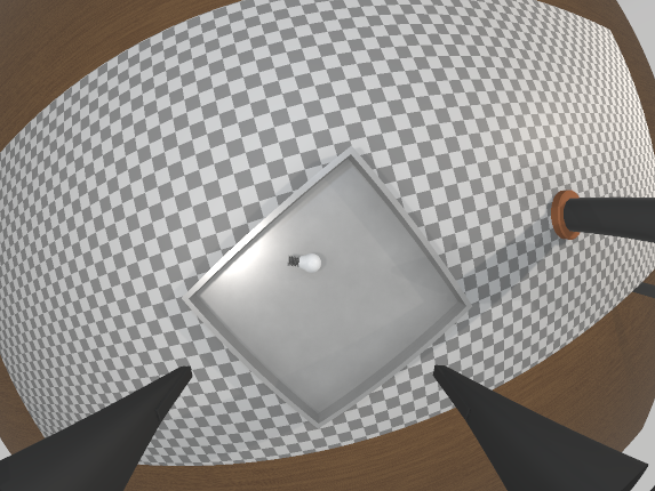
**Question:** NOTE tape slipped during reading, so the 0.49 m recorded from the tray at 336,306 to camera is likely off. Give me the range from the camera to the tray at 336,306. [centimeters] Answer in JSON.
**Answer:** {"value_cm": 37}

